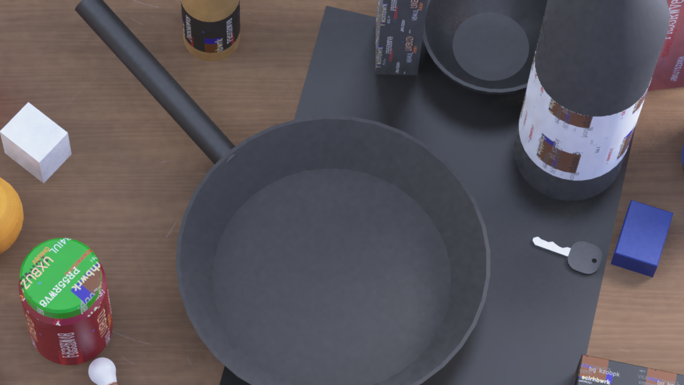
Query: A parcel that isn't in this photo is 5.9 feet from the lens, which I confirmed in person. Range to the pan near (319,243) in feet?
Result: 6
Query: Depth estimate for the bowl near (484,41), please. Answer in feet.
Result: 6.3
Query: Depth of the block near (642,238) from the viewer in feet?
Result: 6
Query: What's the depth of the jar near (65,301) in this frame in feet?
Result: 5.6
